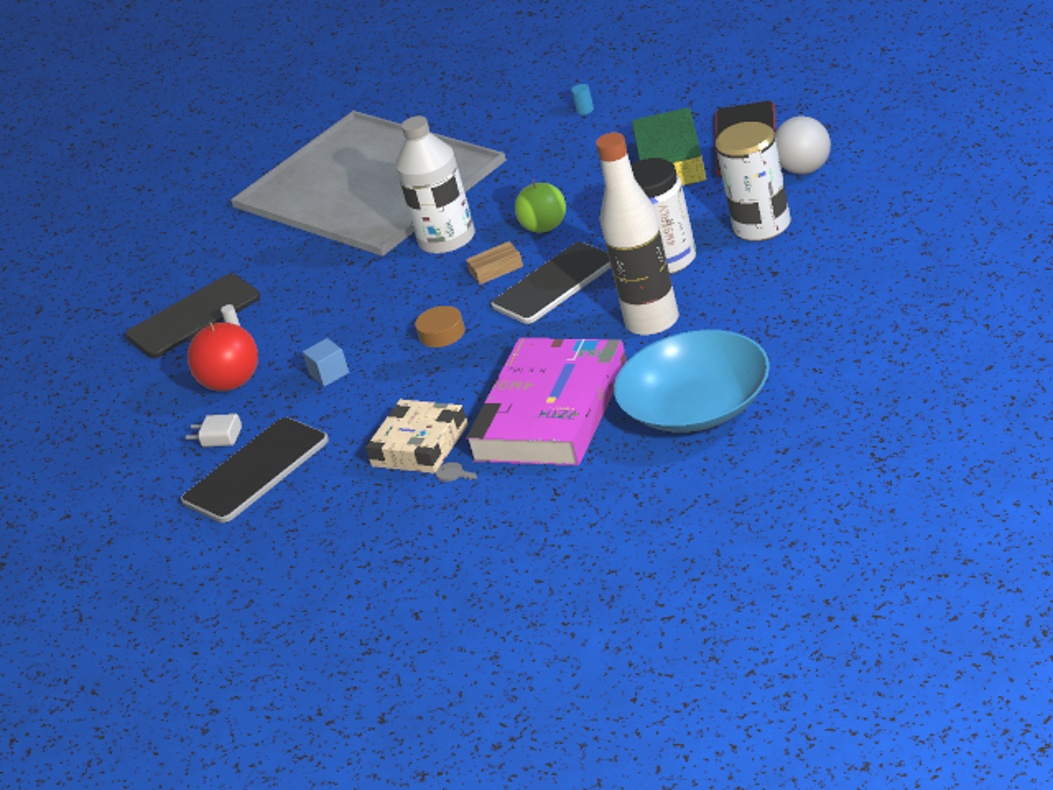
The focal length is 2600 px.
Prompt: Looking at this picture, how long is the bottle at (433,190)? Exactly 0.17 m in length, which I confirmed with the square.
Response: 0.17 m

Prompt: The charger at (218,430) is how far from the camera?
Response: 2.89 m

